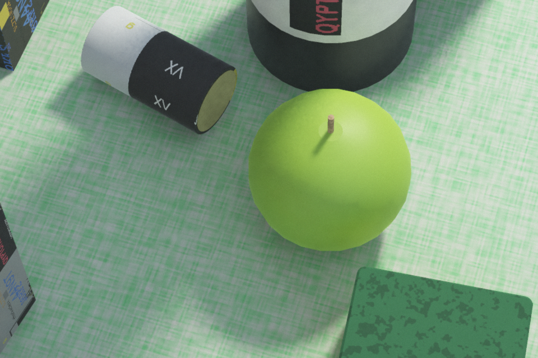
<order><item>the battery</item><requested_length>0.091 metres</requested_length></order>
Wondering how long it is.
0.068 metres
